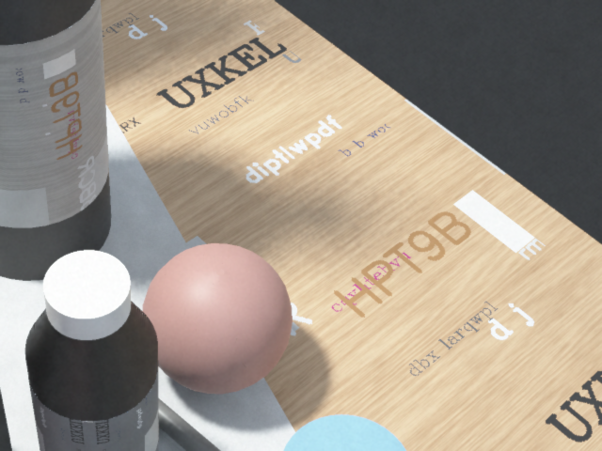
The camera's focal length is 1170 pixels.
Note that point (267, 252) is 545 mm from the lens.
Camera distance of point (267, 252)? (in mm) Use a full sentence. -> Point (267, 252) has a depth from the camera of 545 mm.
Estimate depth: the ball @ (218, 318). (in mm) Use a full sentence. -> The distance from the camera to the ball @ (218, 318) is 448 mm.
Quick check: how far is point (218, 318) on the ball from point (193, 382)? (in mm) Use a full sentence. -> The Euclidean distance from point (218, 318) on the ball to point (193, 382) measures 32 mm.
